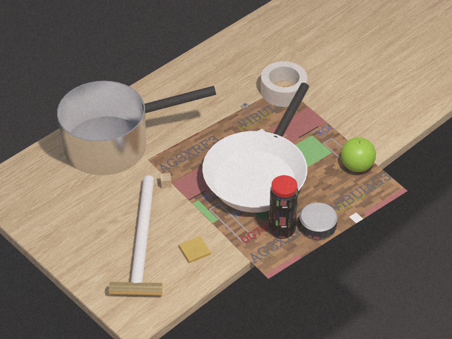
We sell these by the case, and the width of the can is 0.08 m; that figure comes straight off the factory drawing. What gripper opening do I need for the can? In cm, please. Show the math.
True size ≈ 8.0 cm (given)
So the width is 8.0 cm.
